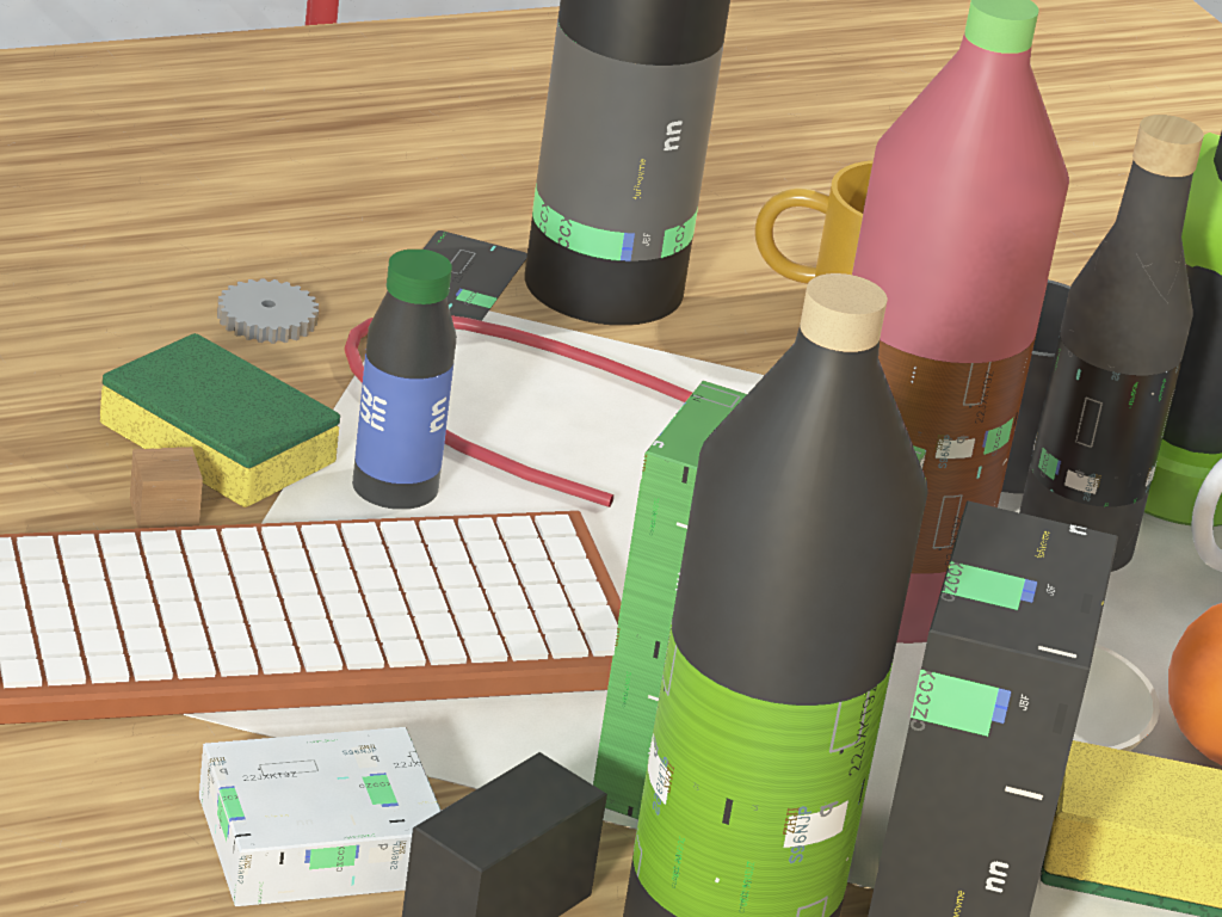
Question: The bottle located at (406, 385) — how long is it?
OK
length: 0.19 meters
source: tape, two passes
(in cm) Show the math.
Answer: Actual span ≈ 19.0 cm (from the question)
No estimate is needed, so the answer is 19.0 cm.
